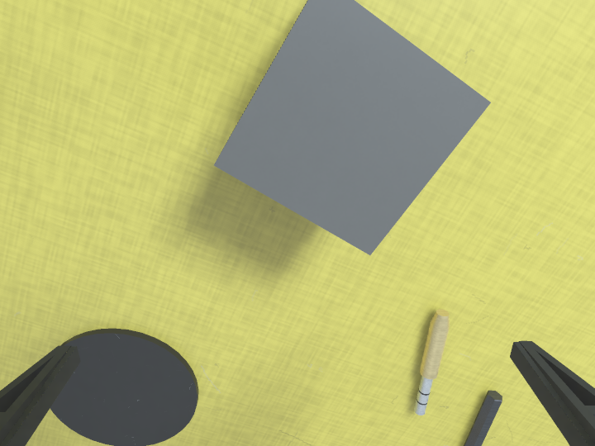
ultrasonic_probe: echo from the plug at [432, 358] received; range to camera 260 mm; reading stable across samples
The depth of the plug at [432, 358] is 260 mm.
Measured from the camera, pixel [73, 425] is 283 mm away.
